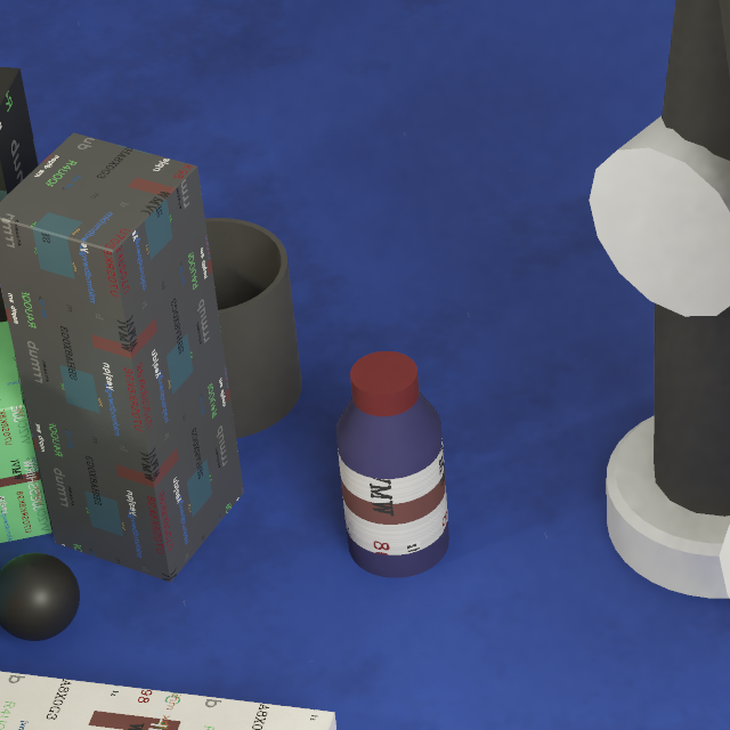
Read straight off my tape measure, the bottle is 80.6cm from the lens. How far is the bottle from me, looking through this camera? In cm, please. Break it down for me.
Distance from the camera ≈ 80.6 cm (given)
So the depth is 80.6 cm.
